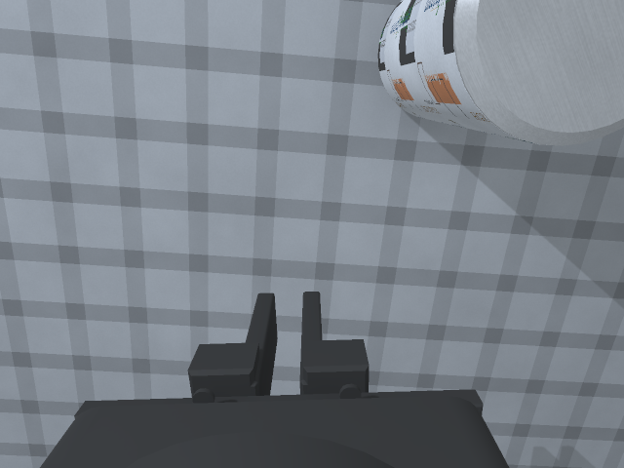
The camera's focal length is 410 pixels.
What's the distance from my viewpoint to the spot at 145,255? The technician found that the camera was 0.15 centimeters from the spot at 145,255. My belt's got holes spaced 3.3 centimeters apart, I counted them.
It looks closer to 25.1 centimeters, so I'd double-check that 0.15 centimeters.
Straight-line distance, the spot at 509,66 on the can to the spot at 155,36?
About 17.8 centimeters.
